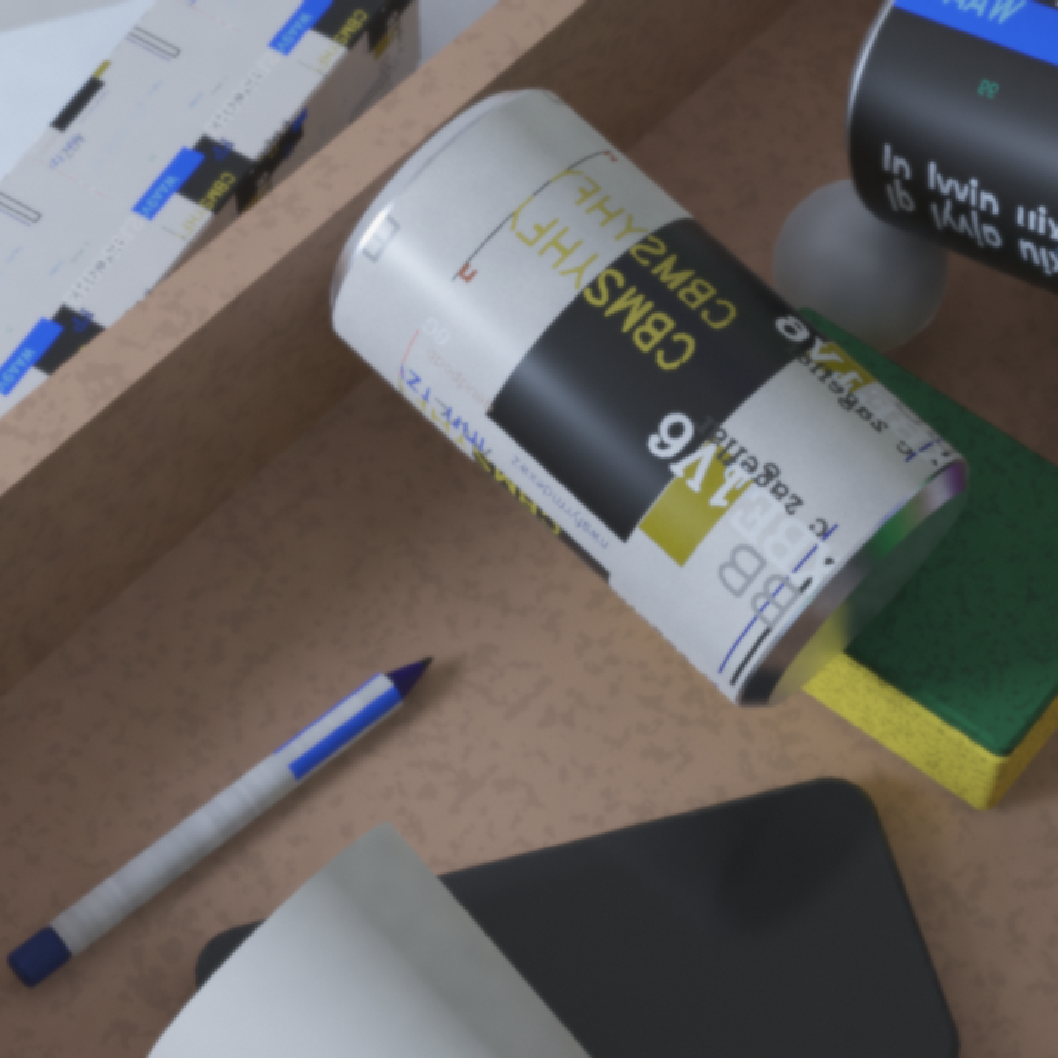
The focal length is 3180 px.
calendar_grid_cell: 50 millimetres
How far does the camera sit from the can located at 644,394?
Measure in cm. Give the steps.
Physical span ≈ 6.4 cm
Endpoints: (528, 510), (751, 270)
Apparent span = √((751 − 528)² + (510 − 270)²) = 328 px
Depth = focal length × physical span / apparent span = 3180 × 6.4 / 328 = 62.0 cm
